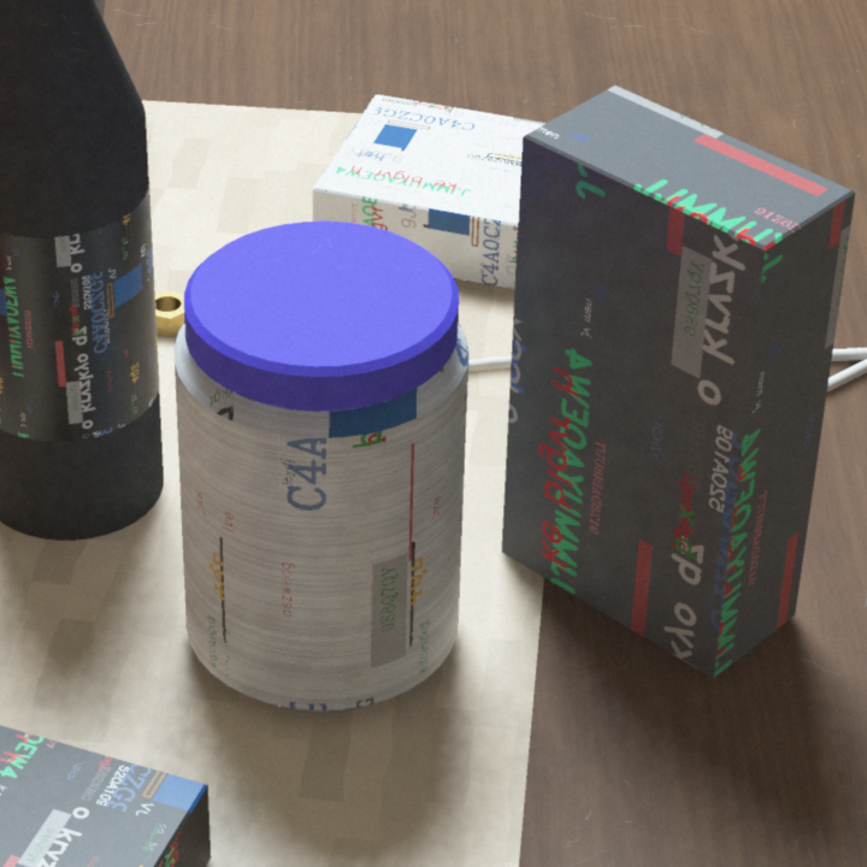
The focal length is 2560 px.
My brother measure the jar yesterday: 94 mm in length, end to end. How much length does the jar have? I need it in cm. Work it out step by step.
Real span ≈ 9.4 cm (your figure)
Answer: 9.4 cm
